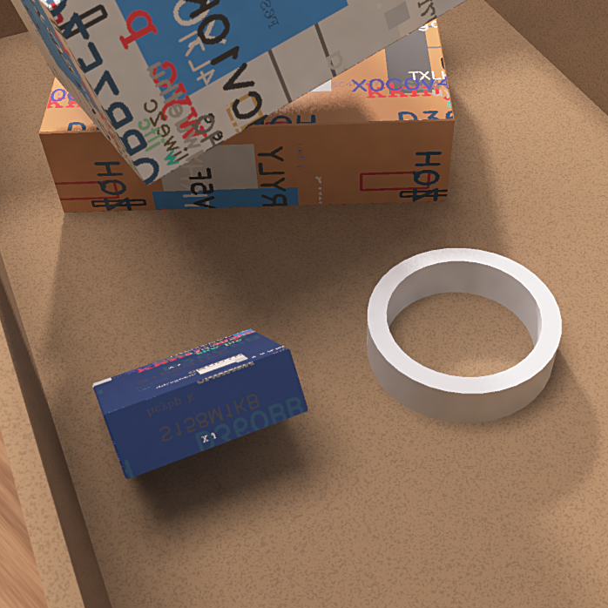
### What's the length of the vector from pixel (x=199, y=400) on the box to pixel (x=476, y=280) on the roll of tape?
It comes to 18cm.

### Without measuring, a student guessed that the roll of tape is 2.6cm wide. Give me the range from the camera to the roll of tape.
49cm, roughly.

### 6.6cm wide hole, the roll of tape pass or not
No

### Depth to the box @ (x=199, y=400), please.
About 38.1cm.

